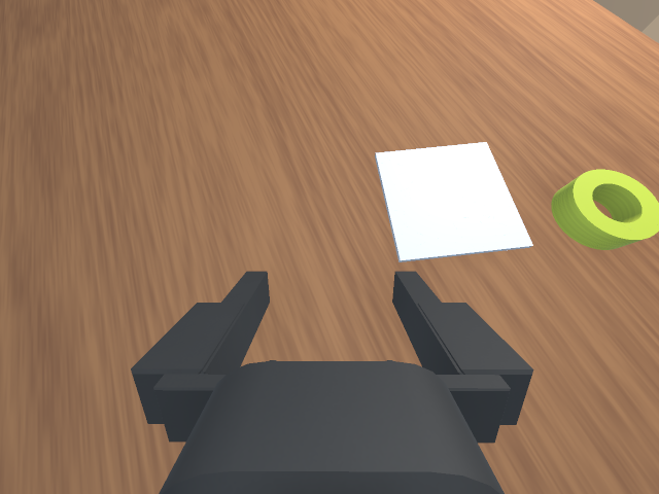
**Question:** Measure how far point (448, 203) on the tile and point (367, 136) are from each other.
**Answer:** approx 9.4 cm

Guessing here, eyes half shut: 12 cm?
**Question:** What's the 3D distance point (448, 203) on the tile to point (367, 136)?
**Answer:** Looks like 9.4 cm.

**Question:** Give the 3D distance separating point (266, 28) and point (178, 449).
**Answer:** roughly 39.6 cm

